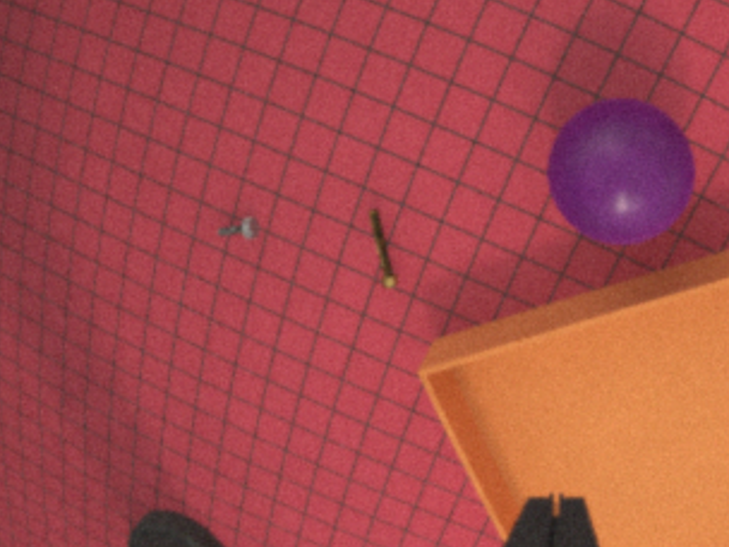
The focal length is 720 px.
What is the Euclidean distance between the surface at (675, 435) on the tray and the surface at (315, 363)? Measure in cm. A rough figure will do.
approximately 22 centimetres

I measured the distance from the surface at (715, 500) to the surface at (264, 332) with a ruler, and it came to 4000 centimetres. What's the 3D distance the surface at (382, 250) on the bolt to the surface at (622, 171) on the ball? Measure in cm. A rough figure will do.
approximately 15 centimetres

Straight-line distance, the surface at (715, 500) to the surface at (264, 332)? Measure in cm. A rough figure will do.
4000 centimetres can't be right. It looks like about 29 centimetres.

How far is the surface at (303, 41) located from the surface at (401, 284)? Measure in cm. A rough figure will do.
approximately 14 centimetres

